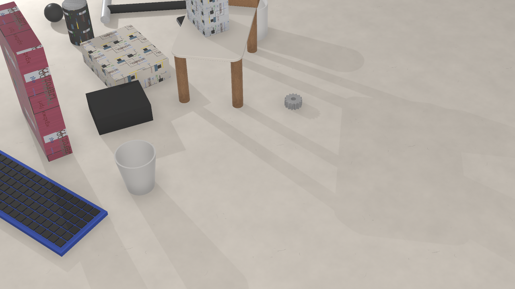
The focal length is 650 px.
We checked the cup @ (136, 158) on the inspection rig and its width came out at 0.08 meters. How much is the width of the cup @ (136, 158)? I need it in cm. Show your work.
Physical size ≈ 8.0 cm, as given
No estimate is needed, so the answer is 8.0 cm.
